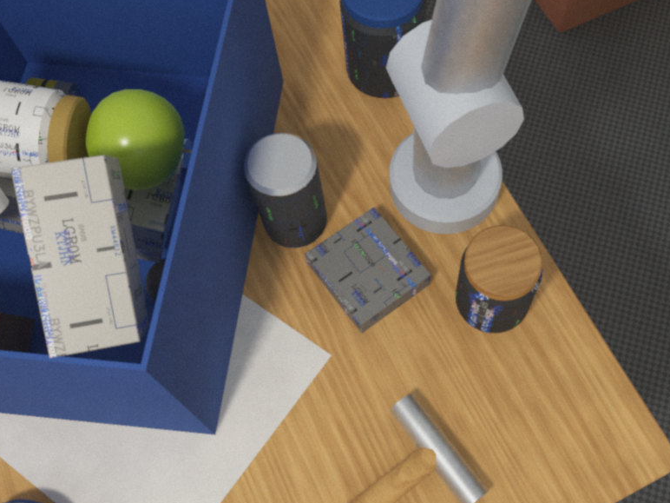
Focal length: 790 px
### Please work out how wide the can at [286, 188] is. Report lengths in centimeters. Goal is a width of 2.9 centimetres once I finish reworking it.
6.3 cm

